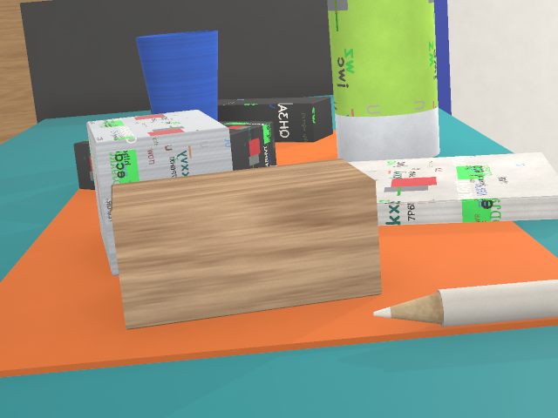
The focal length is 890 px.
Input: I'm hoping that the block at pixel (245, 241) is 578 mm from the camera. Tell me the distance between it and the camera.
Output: 403 mm
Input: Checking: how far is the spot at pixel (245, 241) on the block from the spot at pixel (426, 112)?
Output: 368 mm
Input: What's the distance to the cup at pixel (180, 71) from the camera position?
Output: 829 mm
